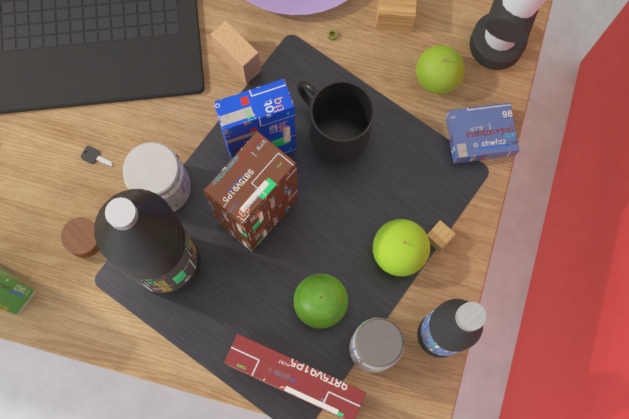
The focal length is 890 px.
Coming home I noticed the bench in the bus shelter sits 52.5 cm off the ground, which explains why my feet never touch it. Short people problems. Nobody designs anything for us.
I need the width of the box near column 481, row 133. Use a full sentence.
In reality, the box near column 481, row 133 is 9 cm wide.
